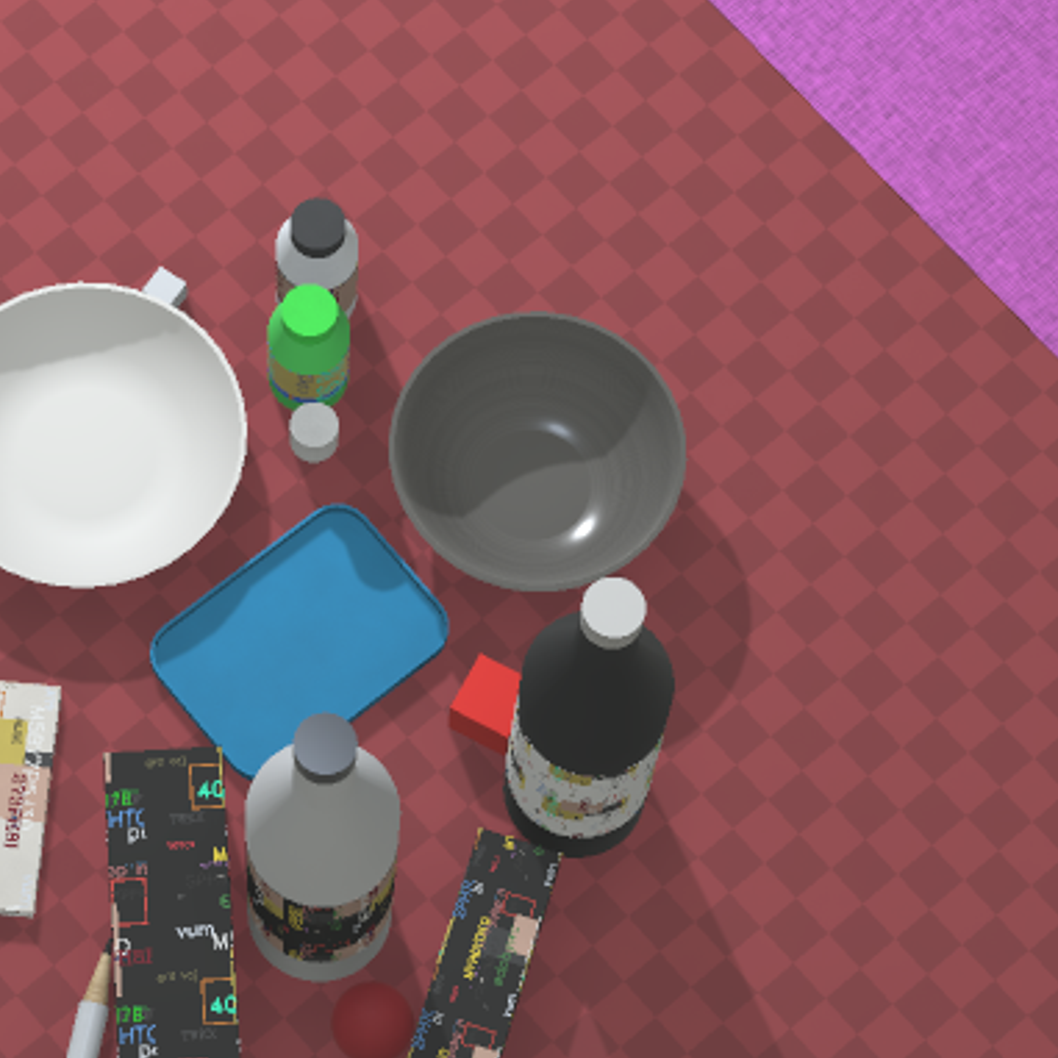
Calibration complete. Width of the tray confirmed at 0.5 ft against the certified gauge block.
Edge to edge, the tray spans 0.5 ft.
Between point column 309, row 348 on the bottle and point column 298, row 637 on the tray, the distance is 0.5 ft.
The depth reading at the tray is 8.4 ft.
